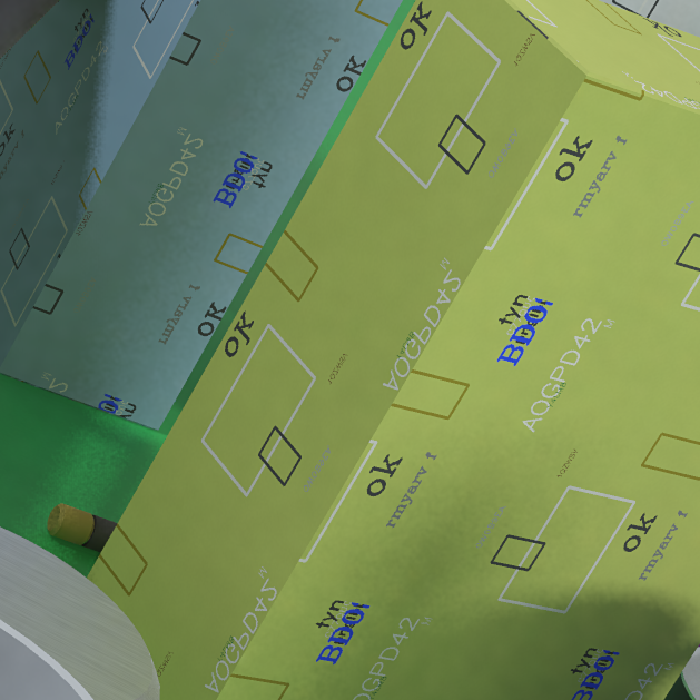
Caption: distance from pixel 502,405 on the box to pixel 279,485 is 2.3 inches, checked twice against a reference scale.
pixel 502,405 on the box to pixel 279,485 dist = 2.3 inches.
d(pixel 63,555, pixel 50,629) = 5.2 inches.
